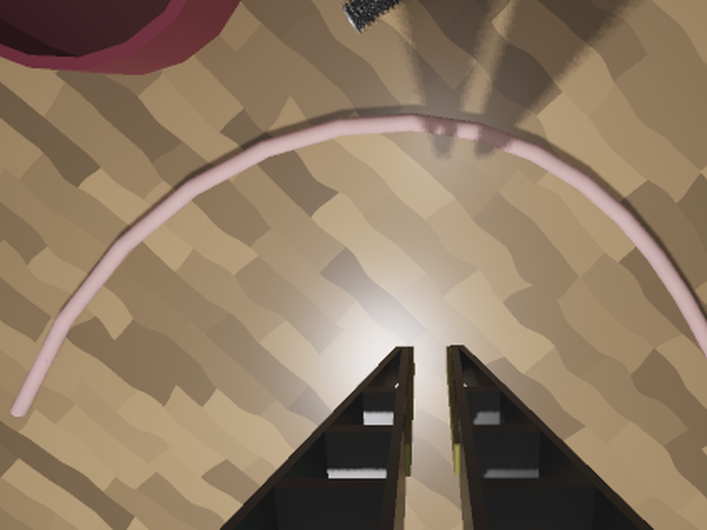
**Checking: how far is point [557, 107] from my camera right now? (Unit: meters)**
about 0.174 metres

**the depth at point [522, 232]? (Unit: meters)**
about 0.19 metres

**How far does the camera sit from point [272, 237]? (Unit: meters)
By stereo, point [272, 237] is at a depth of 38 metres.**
Roughly 0.206 metres. The 38 metres figure must have the wrong number or unit.

